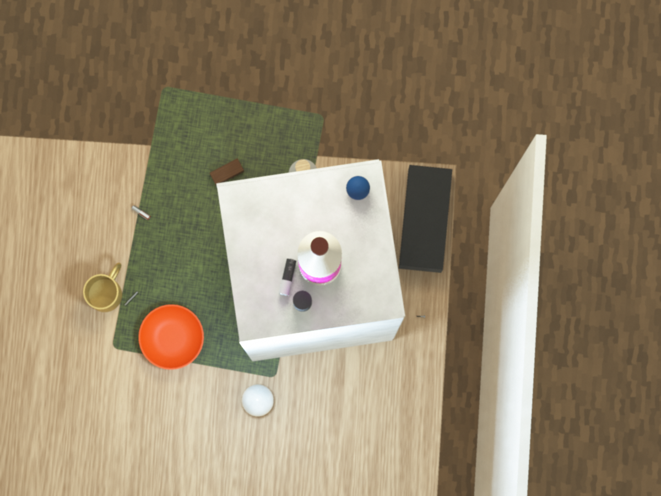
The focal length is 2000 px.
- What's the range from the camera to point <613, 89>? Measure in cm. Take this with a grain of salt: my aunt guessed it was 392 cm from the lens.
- 501 cm
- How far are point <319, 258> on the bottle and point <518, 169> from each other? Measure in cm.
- 100 cm
